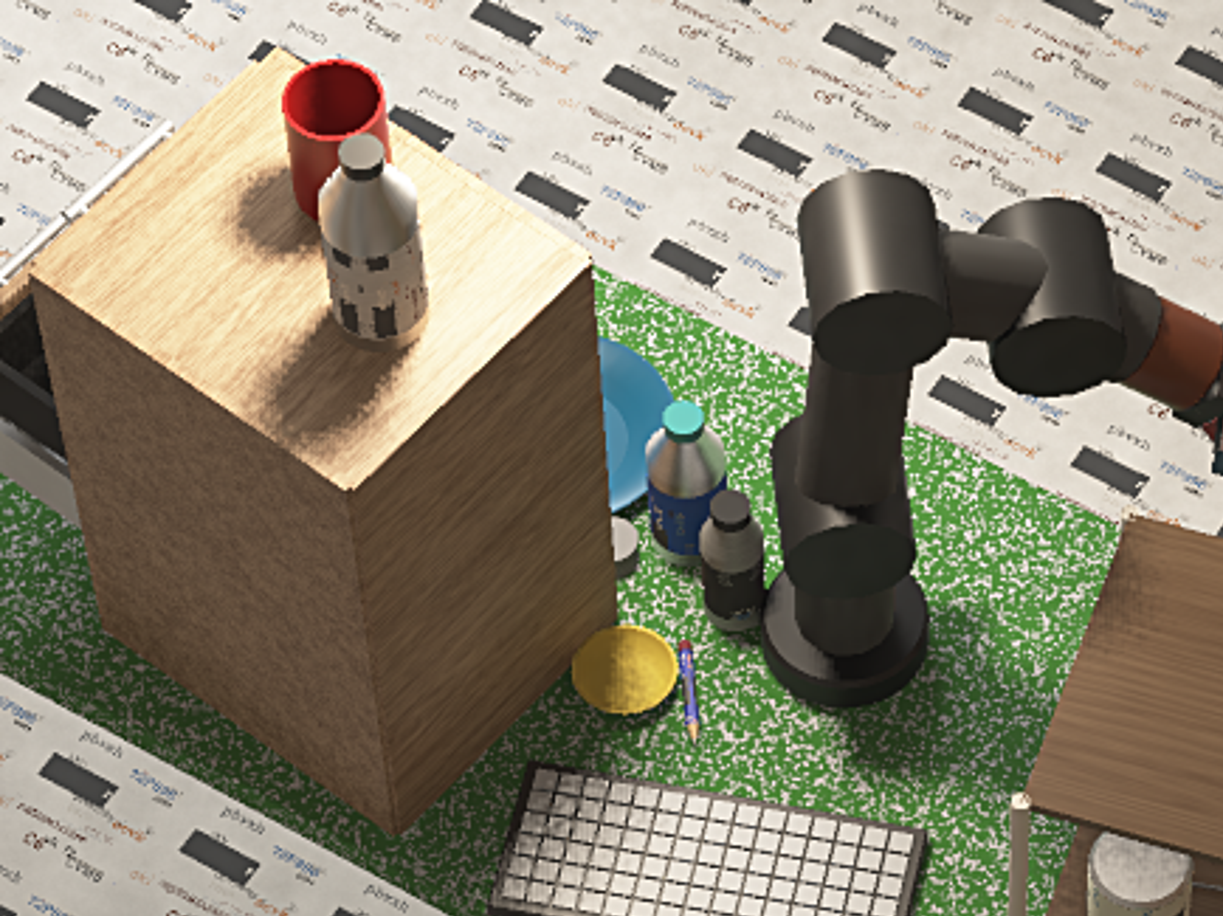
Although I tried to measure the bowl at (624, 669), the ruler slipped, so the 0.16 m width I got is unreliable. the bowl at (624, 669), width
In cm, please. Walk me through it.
Distance ≈ 438.0 cm
Edges: (573, 669), (674, 669)
Size in the image = 674 - 573 = 101 px
Focal length ≈ 5880 px
True size = distance * size in the image / focal length = 438.0 * 101 / 5880 = 7.5 cm
